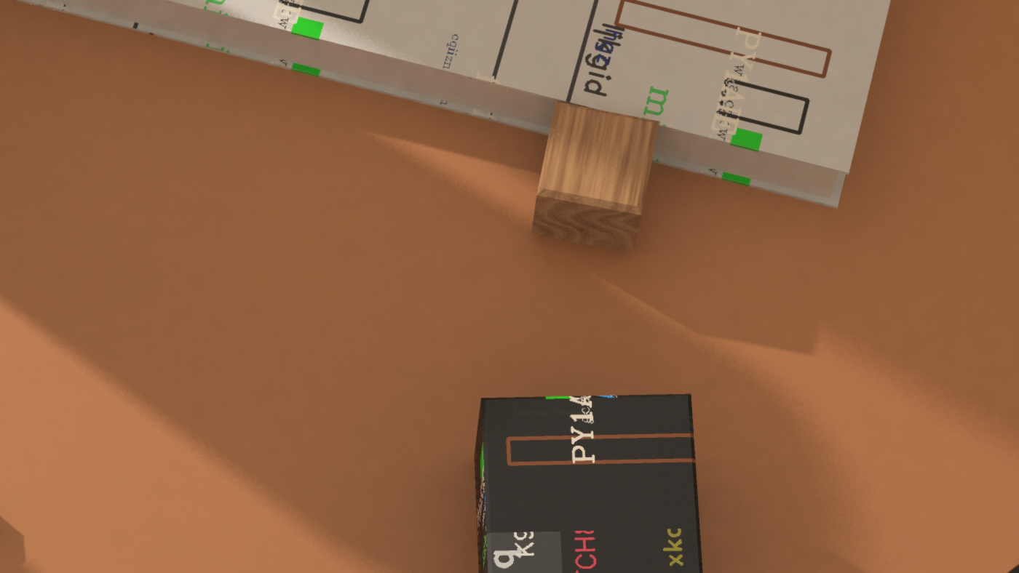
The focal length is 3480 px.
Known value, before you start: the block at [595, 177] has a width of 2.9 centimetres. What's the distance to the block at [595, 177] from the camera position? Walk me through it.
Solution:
Real size ≈ 2.9 cm (from the question)
Edges: (542, 167), (647, 187)
Size in pixels = √((647 − 542)² + (187 − 167)²) = 107 px
Depth = focal length × real size / size in pixels = 3480 × 2.9 / 107 = 94.3 cm
